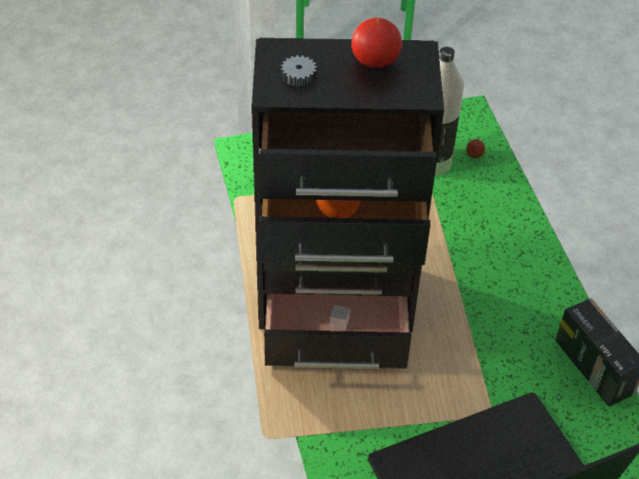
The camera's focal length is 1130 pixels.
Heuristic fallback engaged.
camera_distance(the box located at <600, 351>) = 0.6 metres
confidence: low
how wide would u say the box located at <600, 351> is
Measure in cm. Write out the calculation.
Distance ≈ 210.1 cm
Endpoints: (579, 368), (622, 334)
Span in pixels = √((622 − 579)² + (368 − 334)²) = 55 px
Real span = distance × span in pixels ÷ focal length = 210.1 × 55 ÷ 1130 = 10.2 cm
